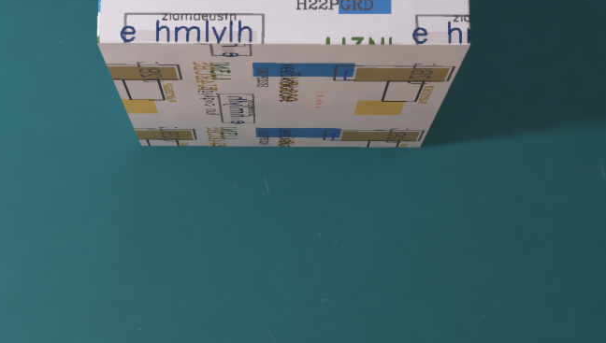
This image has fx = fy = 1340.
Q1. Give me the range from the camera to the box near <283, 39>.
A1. 623 mm.

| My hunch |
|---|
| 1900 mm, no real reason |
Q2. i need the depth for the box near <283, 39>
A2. 623 mm.

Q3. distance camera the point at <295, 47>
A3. 628 mm.

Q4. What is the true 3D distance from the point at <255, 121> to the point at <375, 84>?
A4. 104 mm.

